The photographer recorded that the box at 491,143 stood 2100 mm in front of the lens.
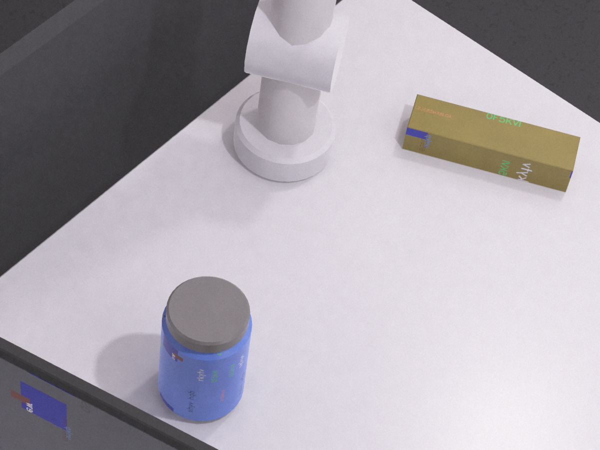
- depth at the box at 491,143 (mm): 2100
